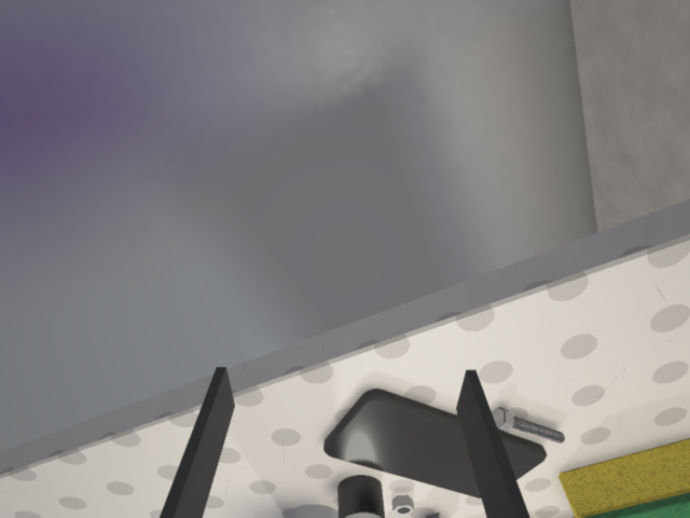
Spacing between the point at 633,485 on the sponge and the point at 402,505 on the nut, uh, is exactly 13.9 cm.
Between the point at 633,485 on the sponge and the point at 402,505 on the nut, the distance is 13.9 cm.
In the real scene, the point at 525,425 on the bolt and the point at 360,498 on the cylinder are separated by 10.8 cm, point to point.
